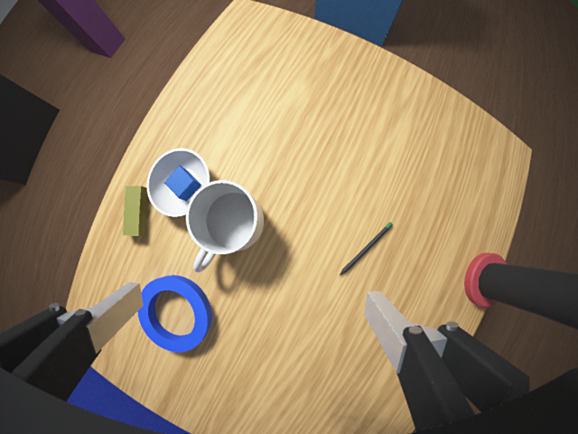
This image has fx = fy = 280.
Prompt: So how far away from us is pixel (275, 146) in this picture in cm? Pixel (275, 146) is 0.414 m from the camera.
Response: 41.4 cm.

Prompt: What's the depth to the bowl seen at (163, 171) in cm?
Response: 39.8 cm.

